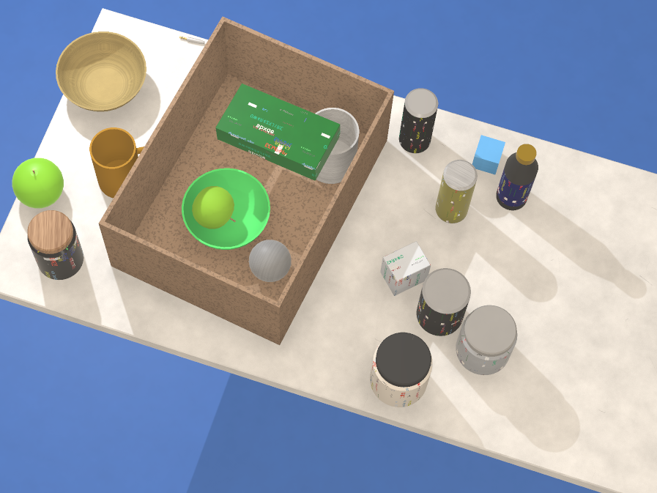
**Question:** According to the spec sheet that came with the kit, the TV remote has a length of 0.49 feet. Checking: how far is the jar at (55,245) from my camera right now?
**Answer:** 7.1 feet

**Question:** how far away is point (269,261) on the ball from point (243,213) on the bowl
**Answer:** 0.4 feet

